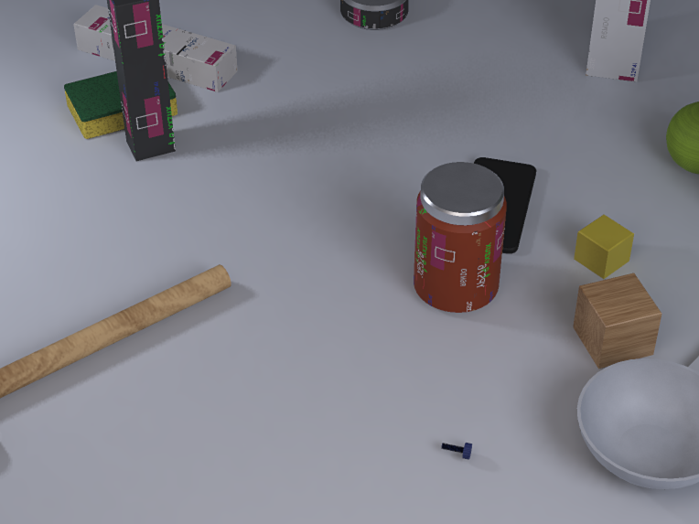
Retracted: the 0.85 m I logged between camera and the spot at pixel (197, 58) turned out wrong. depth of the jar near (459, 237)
~1.31 m
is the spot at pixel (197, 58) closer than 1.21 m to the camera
no
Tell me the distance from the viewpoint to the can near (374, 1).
~1.73 m
